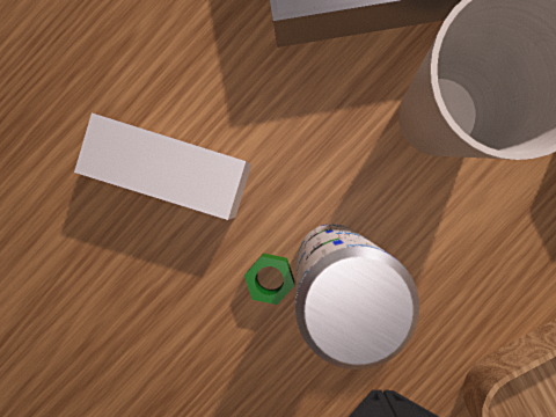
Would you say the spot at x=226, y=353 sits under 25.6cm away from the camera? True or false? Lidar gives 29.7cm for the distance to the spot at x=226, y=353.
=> false
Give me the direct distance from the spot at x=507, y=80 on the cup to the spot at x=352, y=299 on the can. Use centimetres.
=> 18.4
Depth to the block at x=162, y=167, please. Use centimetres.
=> 26.3
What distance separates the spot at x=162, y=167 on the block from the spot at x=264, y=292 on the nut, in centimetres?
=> 11.3
